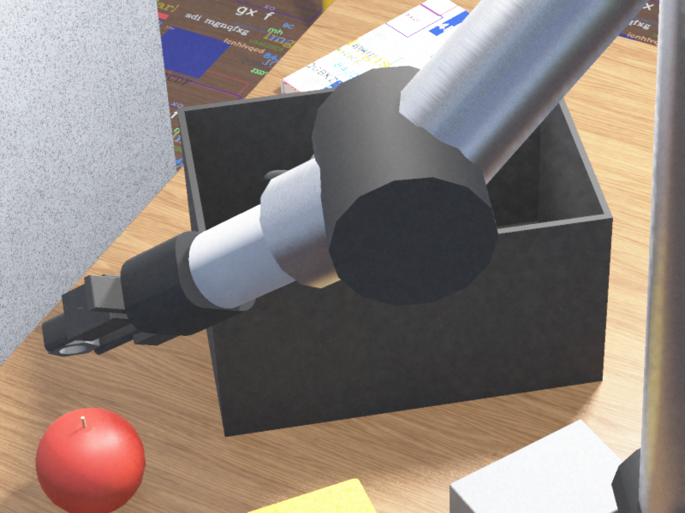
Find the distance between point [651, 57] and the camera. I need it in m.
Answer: 1.94
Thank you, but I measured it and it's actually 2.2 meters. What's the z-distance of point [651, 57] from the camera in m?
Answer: 2.2
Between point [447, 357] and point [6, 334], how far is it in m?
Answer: 0.85
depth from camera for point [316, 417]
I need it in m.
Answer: 1.81
